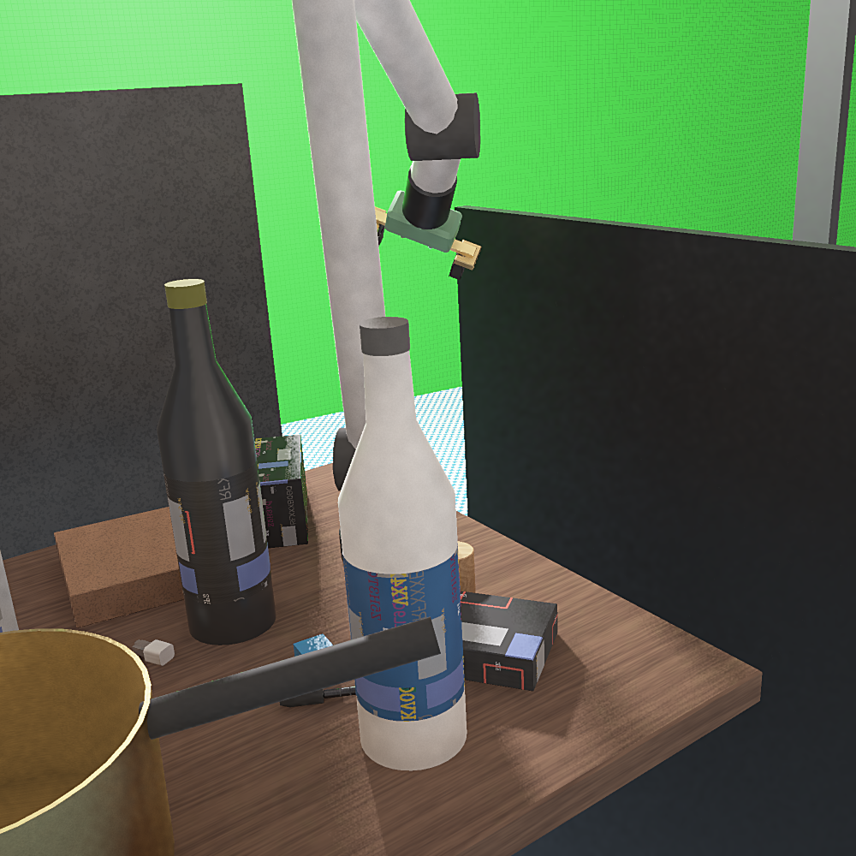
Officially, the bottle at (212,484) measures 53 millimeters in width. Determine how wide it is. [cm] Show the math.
Real size ≈ 5.3 cm, as given
No estimate is needed, so the answer is 5.3 cm.
